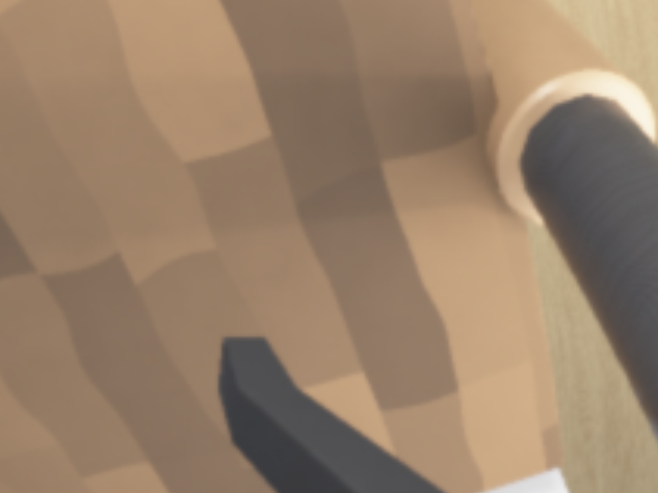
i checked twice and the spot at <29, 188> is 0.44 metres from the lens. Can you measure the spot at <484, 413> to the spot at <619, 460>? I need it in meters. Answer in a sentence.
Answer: I get 1.597 metres.
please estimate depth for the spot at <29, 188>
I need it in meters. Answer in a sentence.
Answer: The depth is 0.44 metres.
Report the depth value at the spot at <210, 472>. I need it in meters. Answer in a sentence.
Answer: That's 0.58 metres.
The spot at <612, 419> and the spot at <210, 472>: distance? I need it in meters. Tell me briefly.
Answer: 1.543 metres
